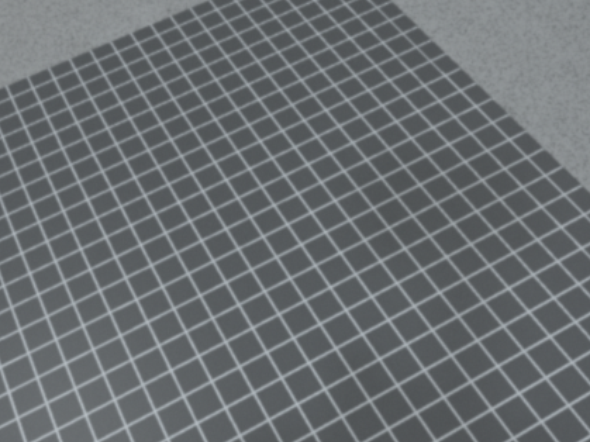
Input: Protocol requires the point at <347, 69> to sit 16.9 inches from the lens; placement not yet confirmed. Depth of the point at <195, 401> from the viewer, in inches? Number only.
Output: 12.9
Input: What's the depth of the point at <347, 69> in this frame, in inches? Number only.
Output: 17.2
